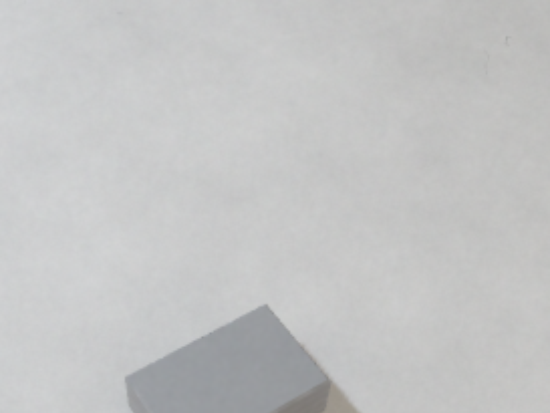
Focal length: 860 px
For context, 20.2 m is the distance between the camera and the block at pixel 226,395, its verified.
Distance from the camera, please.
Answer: That 20.2 m doesn't fit this picture. I'd estimate 20.2 centimetres.
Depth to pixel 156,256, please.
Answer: 24.9 centimetres
